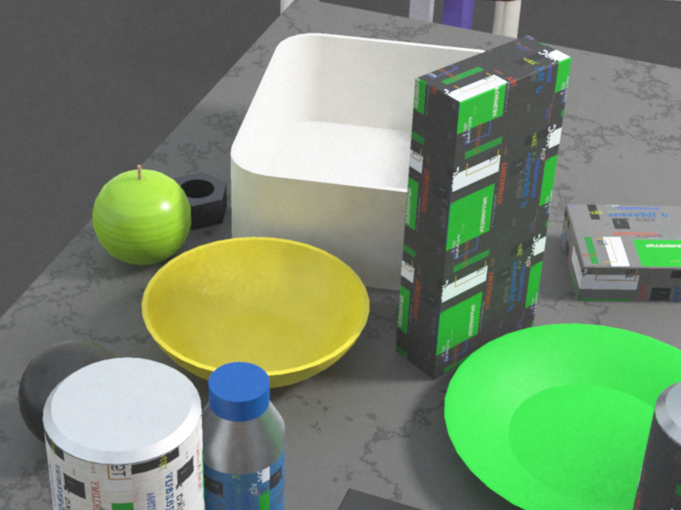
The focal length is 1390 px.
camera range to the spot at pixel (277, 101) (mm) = 1041
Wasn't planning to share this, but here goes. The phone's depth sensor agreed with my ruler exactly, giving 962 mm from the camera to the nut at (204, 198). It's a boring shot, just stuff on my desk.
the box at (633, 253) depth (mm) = 911
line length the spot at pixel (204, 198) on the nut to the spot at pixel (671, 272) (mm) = 318
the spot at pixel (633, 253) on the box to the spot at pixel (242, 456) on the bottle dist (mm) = 344
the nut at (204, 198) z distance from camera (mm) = 962
